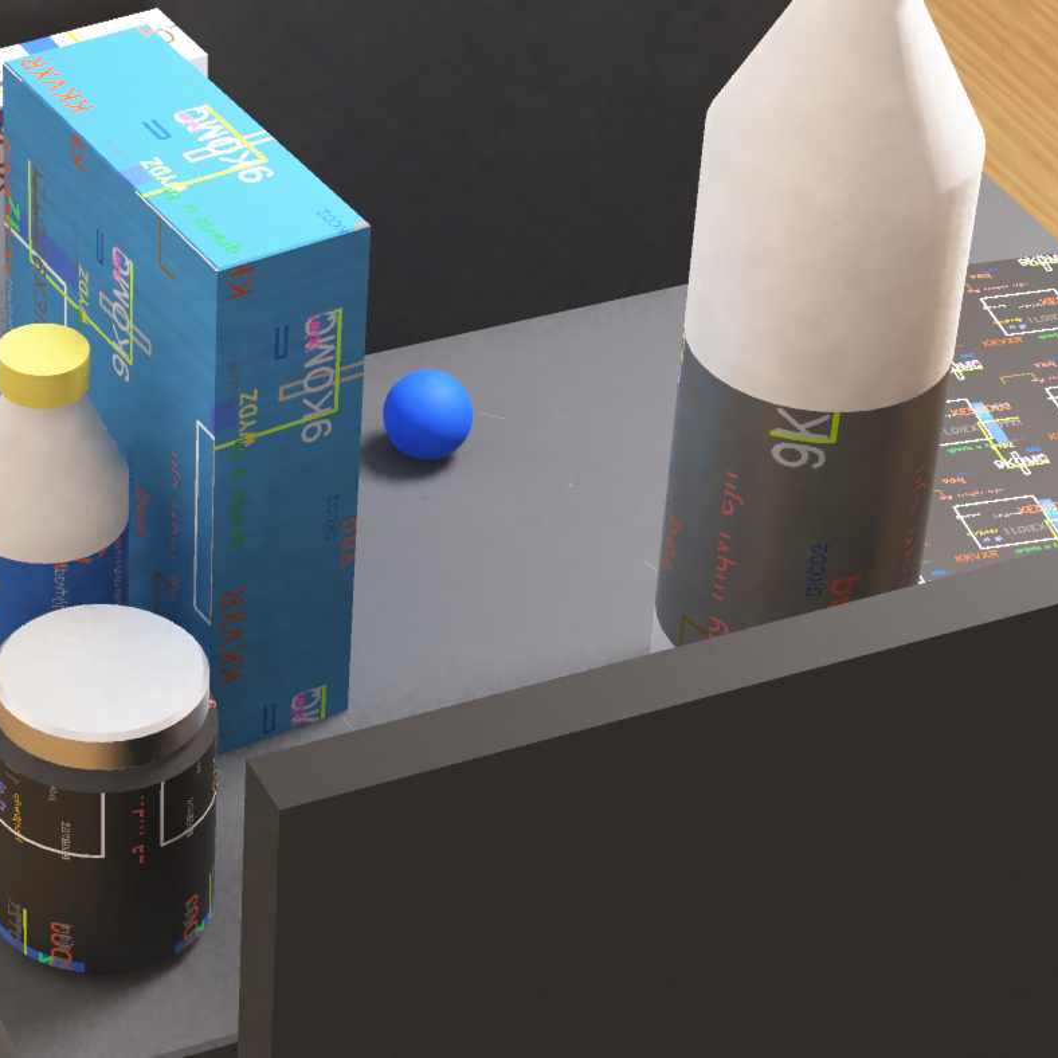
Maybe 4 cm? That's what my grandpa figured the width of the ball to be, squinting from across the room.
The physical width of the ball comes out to 3 cm.
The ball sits 150 cm from the camera.
